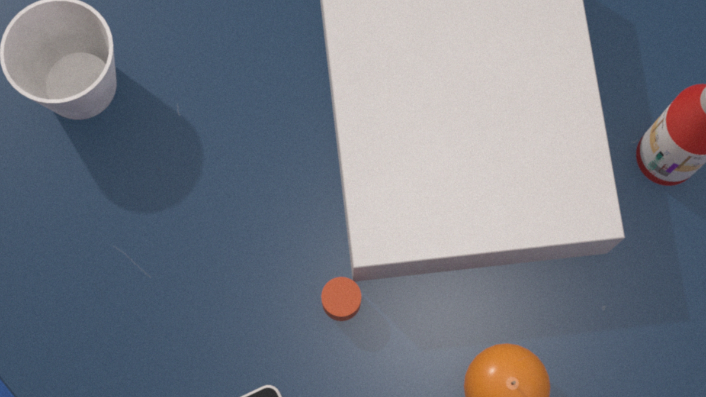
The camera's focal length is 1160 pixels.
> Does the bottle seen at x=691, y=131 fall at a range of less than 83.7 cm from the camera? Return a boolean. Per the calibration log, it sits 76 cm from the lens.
true
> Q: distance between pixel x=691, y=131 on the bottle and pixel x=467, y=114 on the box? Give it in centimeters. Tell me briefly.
Straight line: 15.2 cm.
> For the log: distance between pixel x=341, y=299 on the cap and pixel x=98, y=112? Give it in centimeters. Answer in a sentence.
It comes to 23.4 cm.
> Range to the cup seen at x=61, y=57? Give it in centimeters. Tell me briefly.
87.7 cm from the camera.
